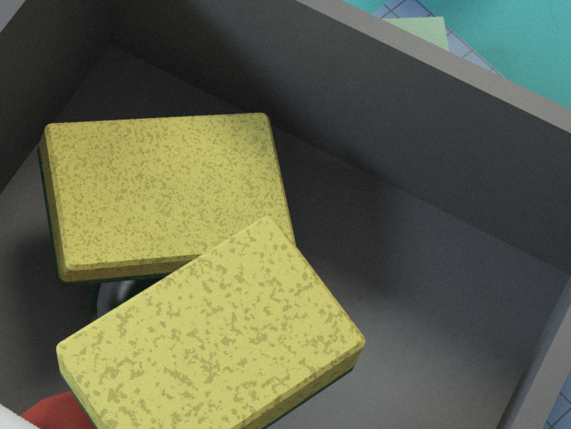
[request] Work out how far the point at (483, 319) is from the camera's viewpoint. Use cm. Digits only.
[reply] 69.9
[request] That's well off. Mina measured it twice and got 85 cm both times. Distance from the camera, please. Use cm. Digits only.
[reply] 85
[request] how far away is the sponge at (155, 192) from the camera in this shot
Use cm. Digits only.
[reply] 79.5
